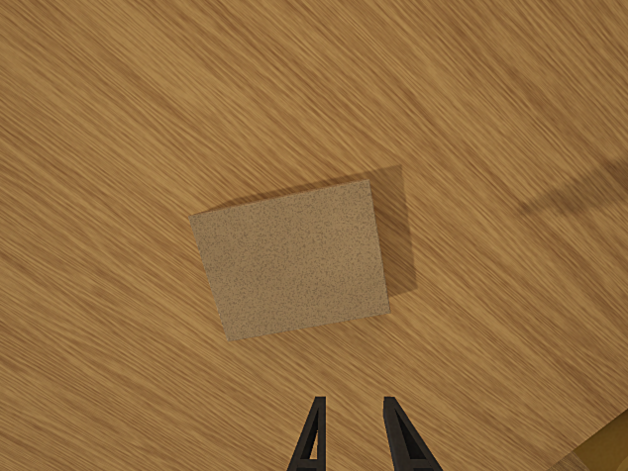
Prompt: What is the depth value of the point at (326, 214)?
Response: 195 mm.

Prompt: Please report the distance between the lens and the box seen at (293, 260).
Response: 203 mm.

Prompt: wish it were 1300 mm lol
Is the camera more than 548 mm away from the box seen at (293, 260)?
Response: No.

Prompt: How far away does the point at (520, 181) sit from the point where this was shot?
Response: 209 mm.

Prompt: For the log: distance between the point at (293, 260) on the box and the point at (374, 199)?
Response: 75 mm.

